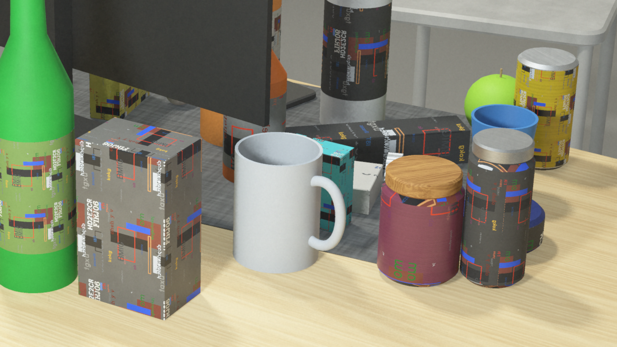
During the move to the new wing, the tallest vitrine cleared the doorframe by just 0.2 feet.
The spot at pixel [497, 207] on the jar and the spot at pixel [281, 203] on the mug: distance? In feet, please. 0.7
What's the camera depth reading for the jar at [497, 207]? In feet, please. 5
